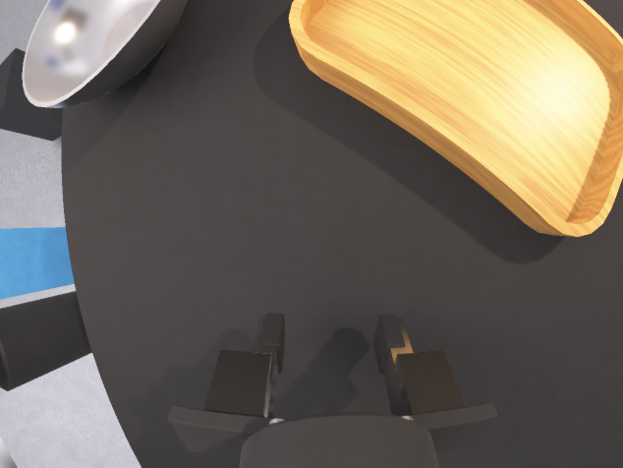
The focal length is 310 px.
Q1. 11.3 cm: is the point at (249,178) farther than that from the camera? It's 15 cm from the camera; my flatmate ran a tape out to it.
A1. Yes

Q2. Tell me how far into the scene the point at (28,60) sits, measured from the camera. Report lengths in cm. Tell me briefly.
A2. 12.3 cm.

